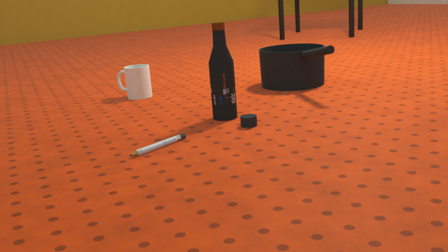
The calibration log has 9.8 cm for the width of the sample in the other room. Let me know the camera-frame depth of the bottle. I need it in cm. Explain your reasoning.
Real size ≈ 5.8 cm
Edge pixels: (209, 72), (234, 70)
Size in the image = sqrt((234 - 209)^2 + (72 - 70)^2) = 25 px
Focal length ≈ 500 px
Distance = focal length * real size / size in the image = 500 * 5.8 / 25 = 116.0 cm
